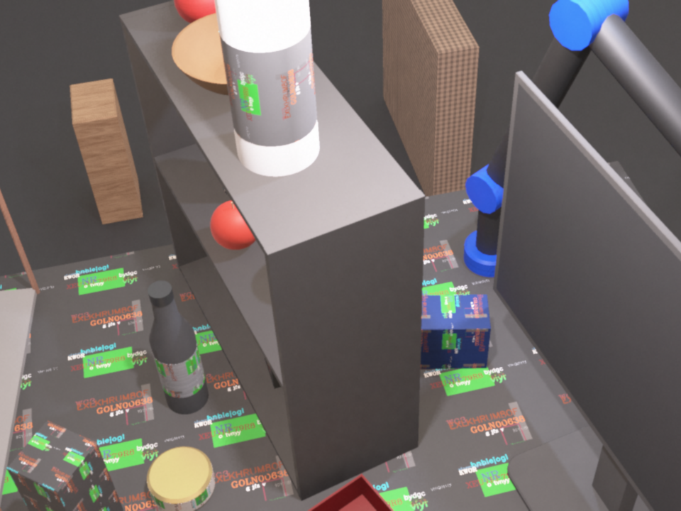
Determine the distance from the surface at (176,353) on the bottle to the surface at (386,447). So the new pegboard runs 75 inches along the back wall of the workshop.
11.9 inches
